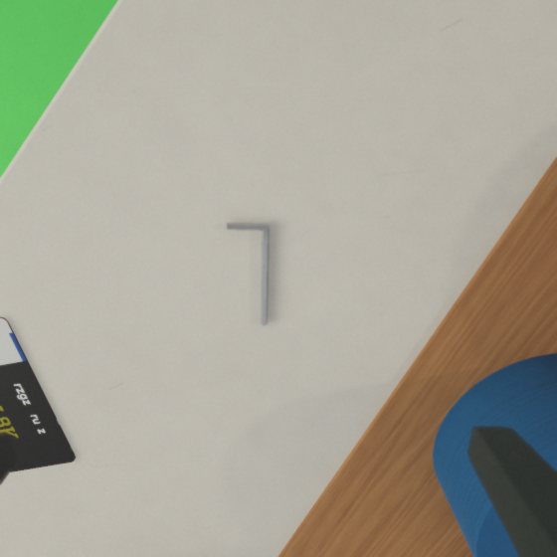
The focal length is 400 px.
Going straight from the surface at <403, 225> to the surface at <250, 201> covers 6.4 cm.
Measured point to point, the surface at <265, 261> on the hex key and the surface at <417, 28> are 10.1 cm apart.
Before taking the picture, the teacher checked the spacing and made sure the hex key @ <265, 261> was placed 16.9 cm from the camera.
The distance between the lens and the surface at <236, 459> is 21.3 cm.
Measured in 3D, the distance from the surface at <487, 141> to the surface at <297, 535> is 22.6 cm.
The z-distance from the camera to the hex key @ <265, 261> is 16.9 cm.
